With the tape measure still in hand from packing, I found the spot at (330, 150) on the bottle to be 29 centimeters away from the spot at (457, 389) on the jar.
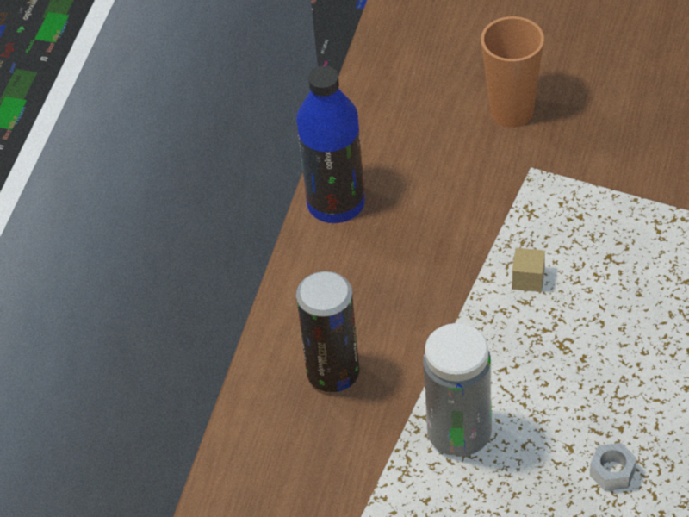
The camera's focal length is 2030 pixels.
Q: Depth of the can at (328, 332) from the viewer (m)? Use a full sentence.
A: Relative to the camera, the can at (328, 332) sits at a depth of 1.71 m.
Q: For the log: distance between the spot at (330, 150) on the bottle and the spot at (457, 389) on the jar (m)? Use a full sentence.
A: The direct distance between the spot at (330, 150) on the bottle and the spot at (457, 389) on the jar works out to 0.29 m.
